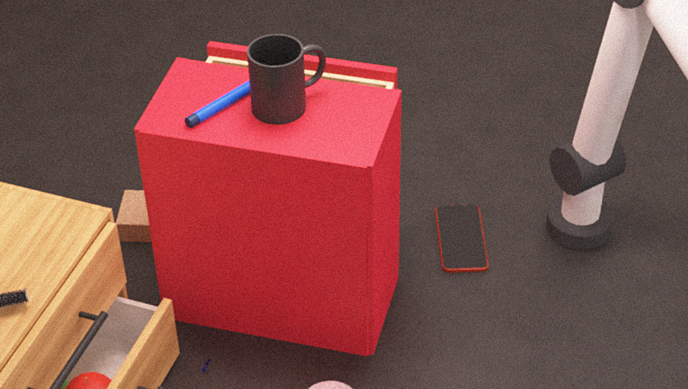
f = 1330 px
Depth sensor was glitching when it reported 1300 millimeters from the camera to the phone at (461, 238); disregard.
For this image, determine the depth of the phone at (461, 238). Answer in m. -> 2.07 metres
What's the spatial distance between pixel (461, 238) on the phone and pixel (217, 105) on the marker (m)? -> 0.51 metres
